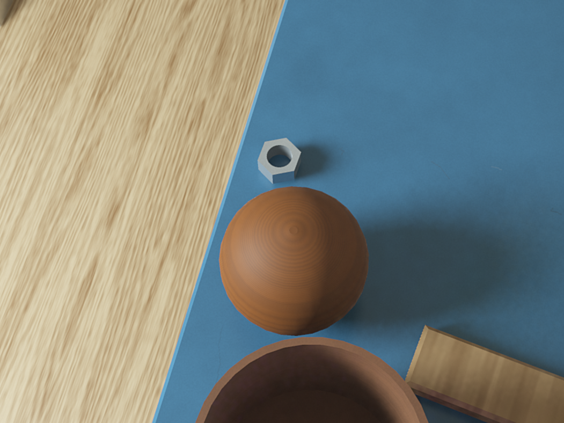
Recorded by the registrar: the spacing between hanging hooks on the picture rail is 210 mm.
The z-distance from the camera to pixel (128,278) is 1304 mm.
